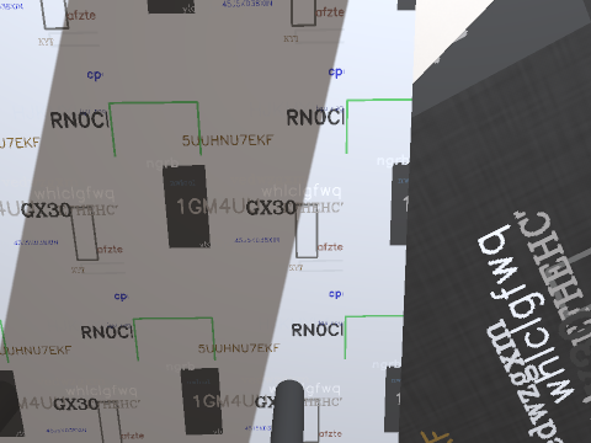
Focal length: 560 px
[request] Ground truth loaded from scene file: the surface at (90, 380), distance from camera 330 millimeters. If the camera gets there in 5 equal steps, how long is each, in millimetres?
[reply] 66 millimeters
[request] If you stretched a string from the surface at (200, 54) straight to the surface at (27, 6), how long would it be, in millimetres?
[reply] 84 millimeters
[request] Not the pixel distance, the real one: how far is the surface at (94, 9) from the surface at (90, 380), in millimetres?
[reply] 204 millimeters
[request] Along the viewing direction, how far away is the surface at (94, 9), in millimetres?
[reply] 271 millimeters
